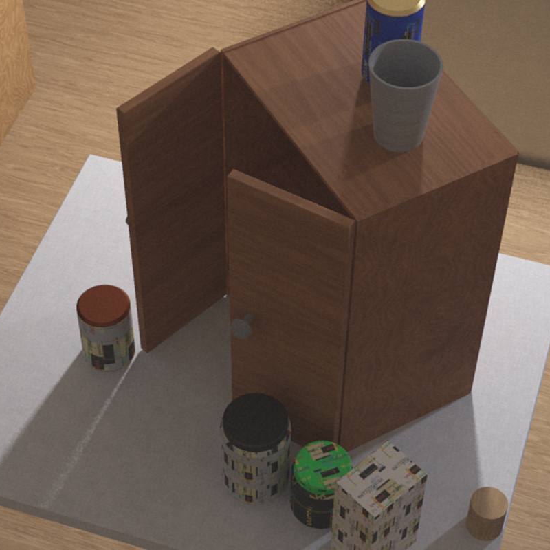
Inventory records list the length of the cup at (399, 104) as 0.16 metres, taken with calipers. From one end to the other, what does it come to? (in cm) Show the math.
Real span = 16.0 cm, as given
So the length is 16.0 cm.
